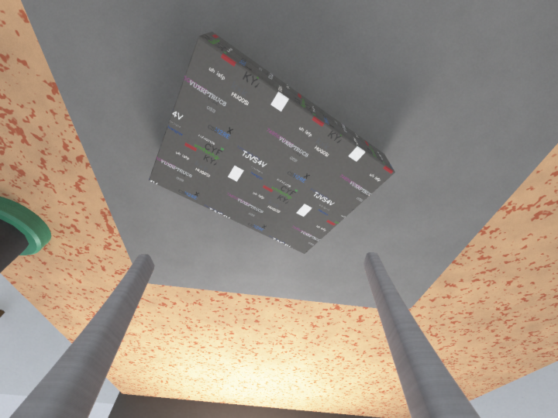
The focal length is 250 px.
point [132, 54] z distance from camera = 7.6 inches
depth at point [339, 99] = 8.1 inches
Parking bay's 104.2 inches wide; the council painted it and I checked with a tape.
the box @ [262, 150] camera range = 7.9 inches
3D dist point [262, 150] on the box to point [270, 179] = 1.1 inches
